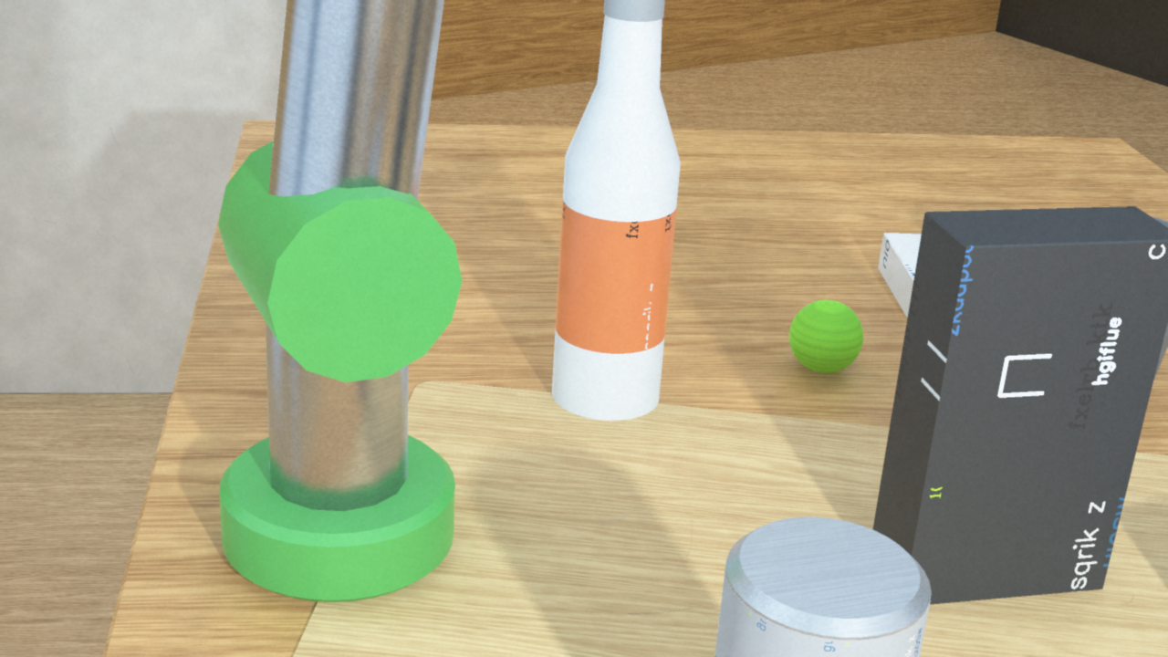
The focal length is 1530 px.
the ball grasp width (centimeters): 4
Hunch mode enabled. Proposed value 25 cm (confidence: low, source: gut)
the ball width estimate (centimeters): 4
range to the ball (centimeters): 87
